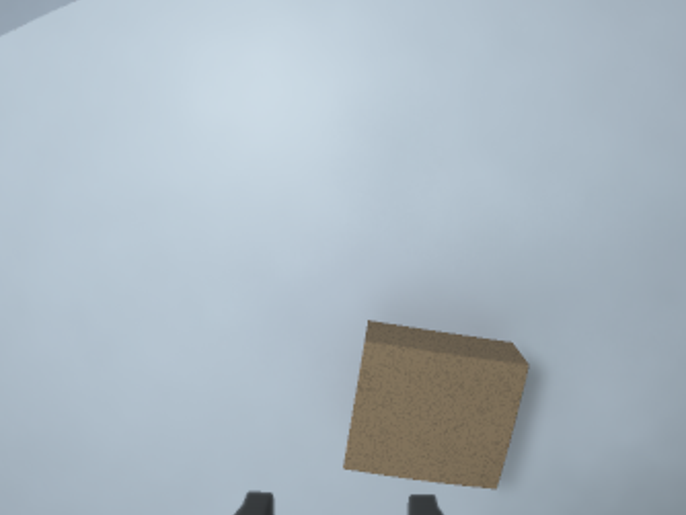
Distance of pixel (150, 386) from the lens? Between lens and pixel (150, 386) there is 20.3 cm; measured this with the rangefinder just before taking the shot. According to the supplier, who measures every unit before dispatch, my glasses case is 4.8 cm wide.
20.3 cm.
